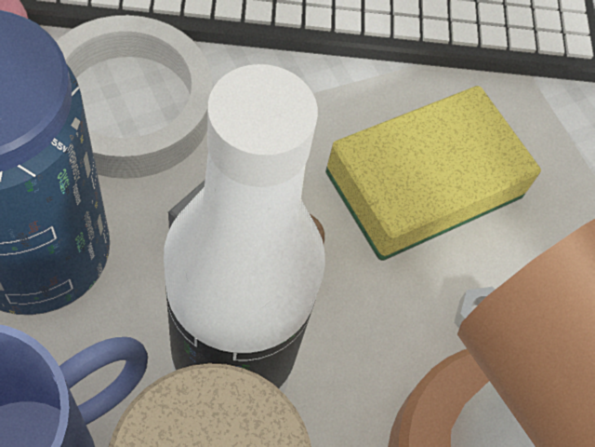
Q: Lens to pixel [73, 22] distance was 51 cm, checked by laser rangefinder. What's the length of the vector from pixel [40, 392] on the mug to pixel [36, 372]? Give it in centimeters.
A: 3.5
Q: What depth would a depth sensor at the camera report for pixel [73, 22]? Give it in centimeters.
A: 51
